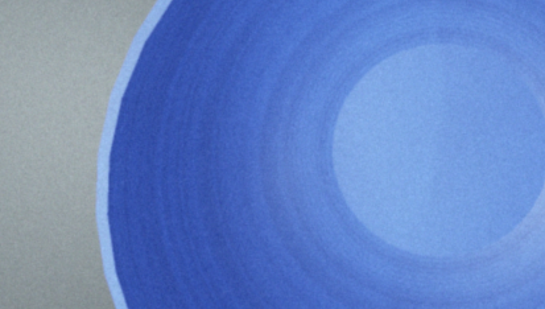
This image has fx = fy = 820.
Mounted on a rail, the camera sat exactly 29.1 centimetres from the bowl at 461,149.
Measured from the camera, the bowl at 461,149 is 29.1 centimetres away.
